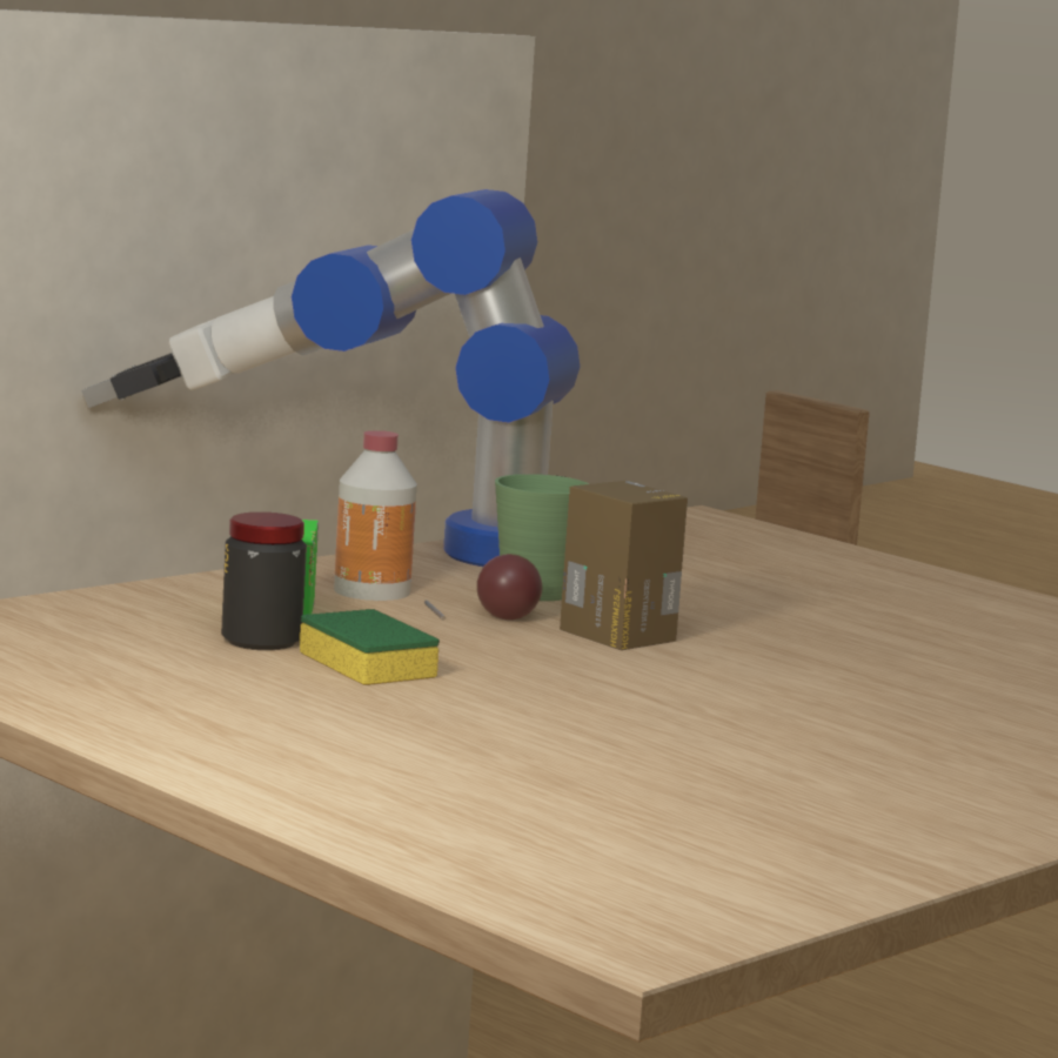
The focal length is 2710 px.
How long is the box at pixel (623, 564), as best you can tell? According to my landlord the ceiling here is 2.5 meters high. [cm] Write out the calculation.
Depth ≈ 227.5 cm
Opposite edges: (617, 649), (629, 482)
Span in the image = sqrt((629 - 617)^2 + (649 - 482)^2) = 167 px
True span = depth * span in the image / focal length = 227.5 * 167 / 2710 = 14.0 cm
